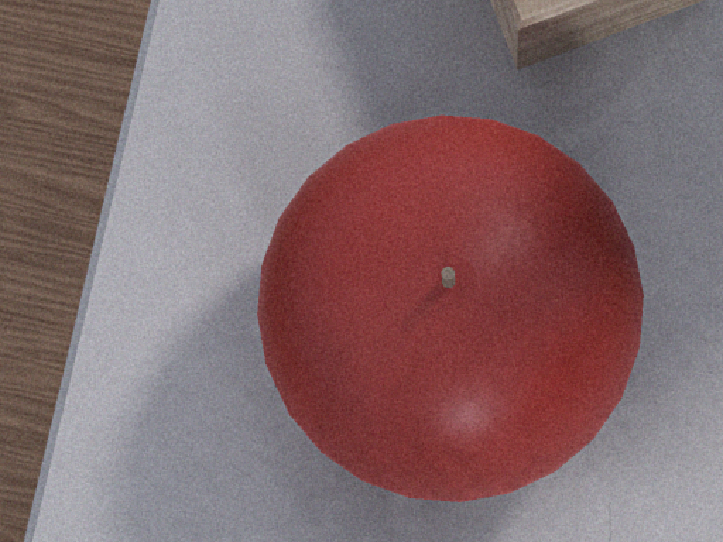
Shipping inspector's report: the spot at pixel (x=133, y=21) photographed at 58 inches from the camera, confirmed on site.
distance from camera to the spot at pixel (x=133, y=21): 58 inches
